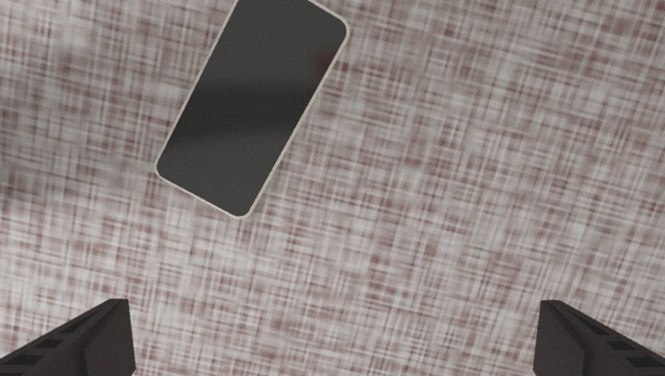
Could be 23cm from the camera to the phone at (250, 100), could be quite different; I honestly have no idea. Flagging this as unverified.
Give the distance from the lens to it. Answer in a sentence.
The range from the camera to the phone at (250, 100) is 31.4cm.
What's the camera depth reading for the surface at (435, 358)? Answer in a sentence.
The distance from the camera to the surface at (435, 358) is 36.4cm.
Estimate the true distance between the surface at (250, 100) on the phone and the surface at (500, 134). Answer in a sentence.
From the surface at (250, 100) on the phone to the surface at (500, 134) it is 16.1cm.
